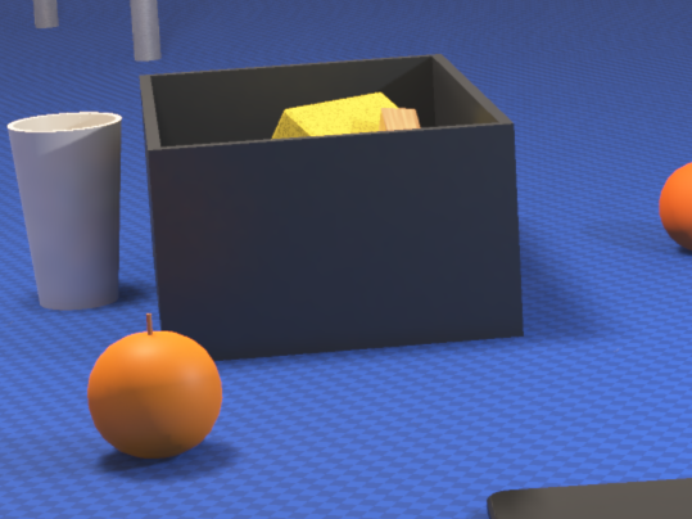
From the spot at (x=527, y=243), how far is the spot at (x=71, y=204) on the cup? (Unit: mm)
312 mm.
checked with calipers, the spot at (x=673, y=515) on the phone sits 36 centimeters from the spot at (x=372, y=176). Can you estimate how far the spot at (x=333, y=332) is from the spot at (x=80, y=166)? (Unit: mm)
205 mm.
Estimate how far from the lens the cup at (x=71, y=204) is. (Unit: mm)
1453 mm.
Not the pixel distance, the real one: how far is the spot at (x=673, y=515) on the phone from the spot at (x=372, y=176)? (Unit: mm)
360 mm.
